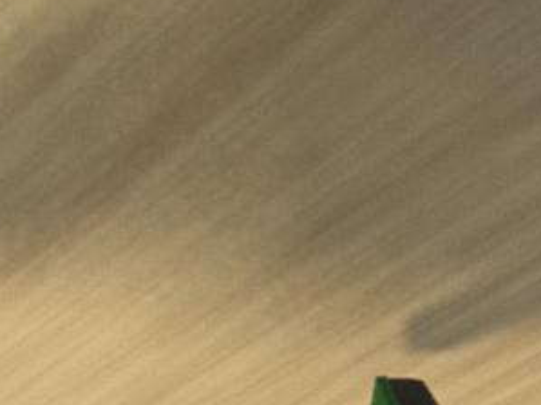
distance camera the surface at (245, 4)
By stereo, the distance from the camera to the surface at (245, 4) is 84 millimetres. 84 millimetres
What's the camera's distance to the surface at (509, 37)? 91 millimetres
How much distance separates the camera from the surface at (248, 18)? 85 millimetres
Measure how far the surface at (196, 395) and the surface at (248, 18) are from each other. 56 millimetres
